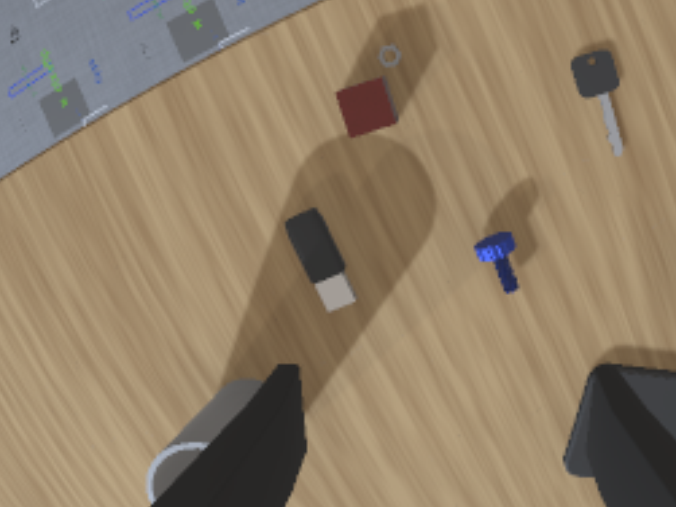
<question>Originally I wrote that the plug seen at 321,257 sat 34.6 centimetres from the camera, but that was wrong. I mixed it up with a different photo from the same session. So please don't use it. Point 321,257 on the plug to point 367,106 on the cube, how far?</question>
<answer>7.7 centimetres</answer>
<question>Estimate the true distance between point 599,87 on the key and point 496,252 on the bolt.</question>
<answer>9.2 centimetres</answer>
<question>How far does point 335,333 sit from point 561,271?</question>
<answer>12 centimetres</answer>
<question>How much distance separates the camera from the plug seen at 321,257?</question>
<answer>31.9 centimetres</answer>
